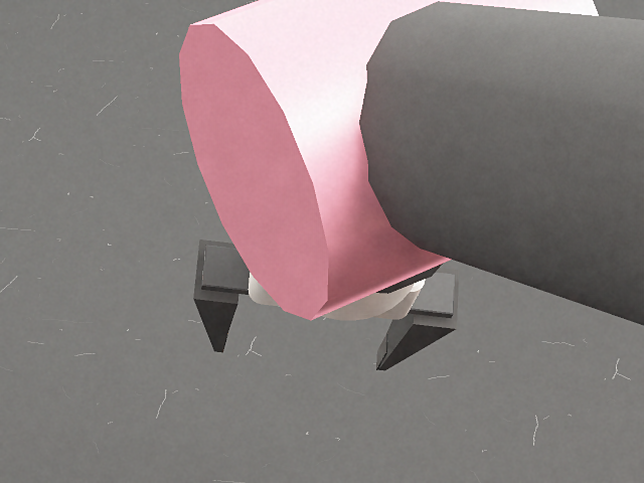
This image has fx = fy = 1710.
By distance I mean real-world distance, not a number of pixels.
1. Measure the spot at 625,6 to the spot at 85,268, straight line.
~49 cm
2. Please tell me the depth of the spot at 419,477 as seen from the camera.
~95.3 cm
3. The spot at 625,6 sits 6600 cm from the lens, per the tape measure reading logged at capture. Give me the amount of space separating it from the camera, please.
6600 cm can't be right. It looks like about 134.5 cm.
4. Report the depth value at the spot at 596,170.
~43.3 cm
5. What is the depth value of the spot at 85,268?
~114 cm
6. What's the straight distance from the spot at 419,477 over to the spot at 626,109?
~55 cm
